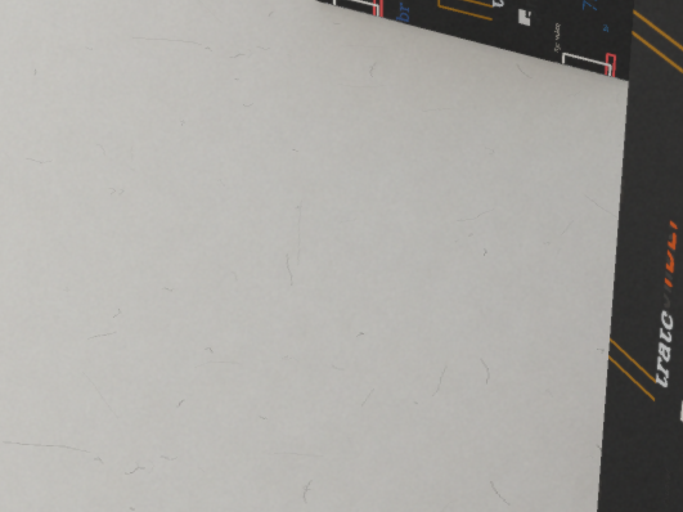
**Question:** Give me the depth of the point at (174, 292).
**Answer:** 0.558 metres

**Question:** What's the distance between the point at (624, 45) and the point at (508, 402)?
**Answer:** 0.136 metres

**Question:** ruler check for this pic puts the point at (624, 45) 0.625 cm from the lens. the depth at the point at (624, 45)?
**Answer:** It looks closer to 0.625 metres, so I'd double-check that 0.625 cm.

